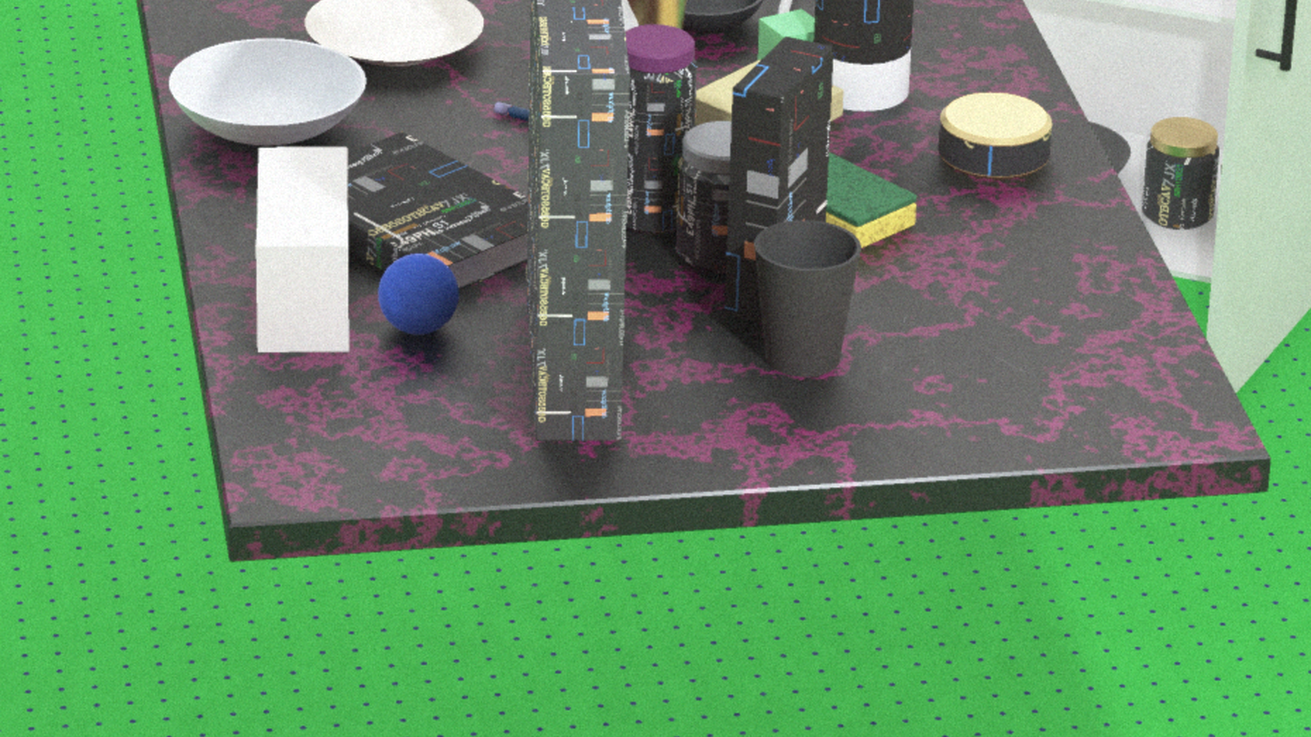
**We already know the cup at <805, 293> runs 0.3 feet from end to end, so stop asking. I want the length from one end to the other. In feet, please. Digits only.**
0.3

